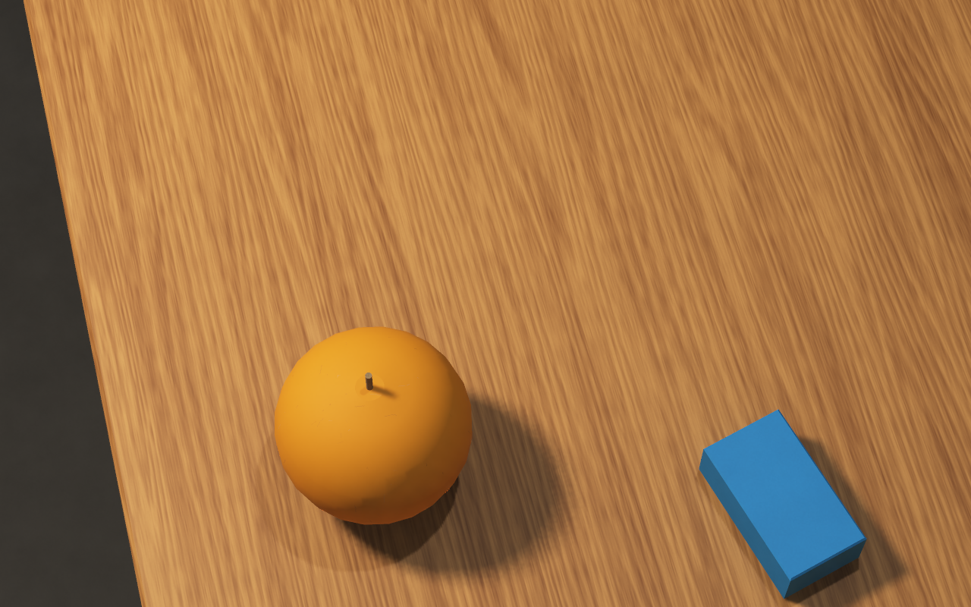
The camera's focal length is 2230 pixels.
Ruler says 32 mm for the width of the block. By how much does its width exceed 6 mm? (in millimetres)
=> 26
